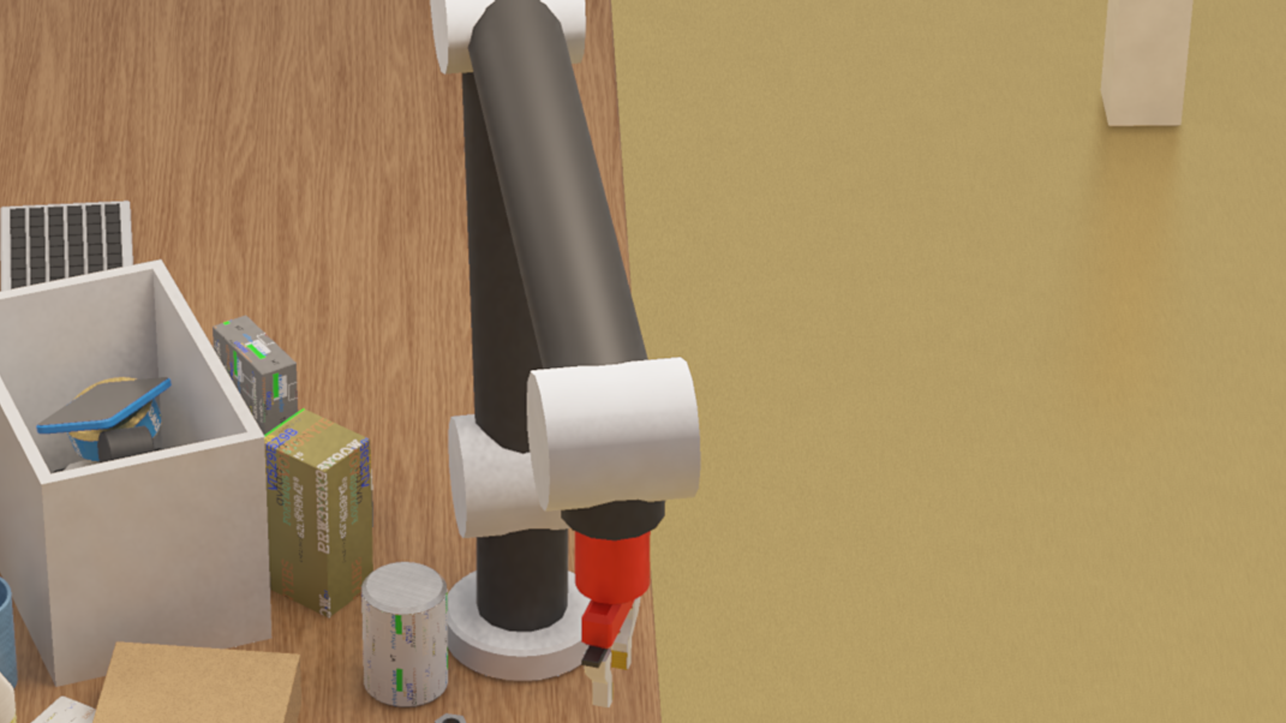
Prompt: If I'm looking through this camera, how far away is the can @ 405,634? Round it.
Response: 415 cm.

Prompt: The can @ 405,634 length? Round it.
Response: 13 cm.

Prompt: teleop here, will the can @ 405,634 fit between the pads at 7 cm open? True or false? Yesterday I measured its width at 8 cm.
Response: False.

